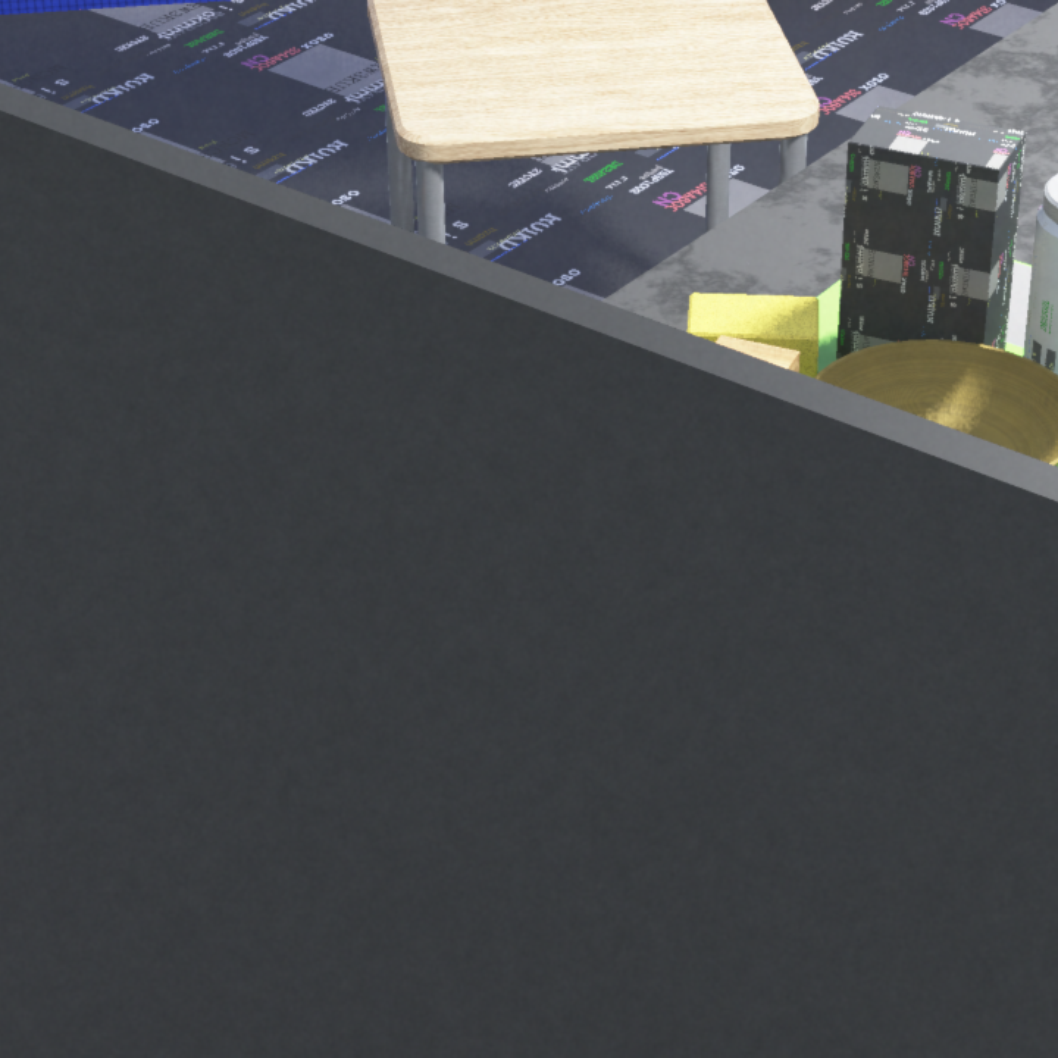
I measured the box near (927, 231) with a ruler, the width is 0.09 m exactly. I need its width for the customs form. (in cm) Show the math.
Physical size = 9.0 cm (from the question)
There's nothing to calculate: the width is 9.0 cm.
